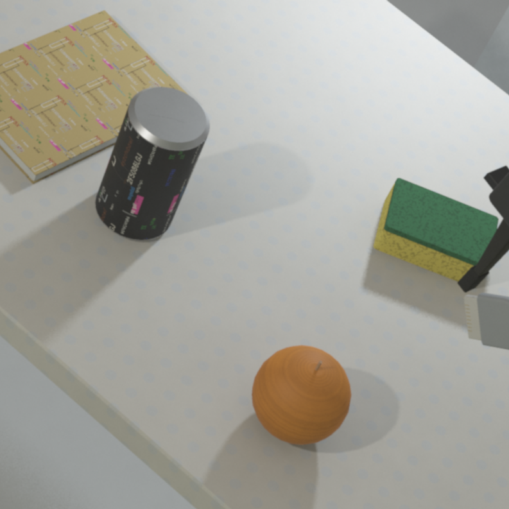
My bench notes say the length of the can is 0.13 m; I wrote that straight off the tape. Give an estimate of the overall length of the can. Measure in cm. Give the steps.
Physical size = 13.0 cm, as given
There's nothing to calculate: the length is 13.0 cm.
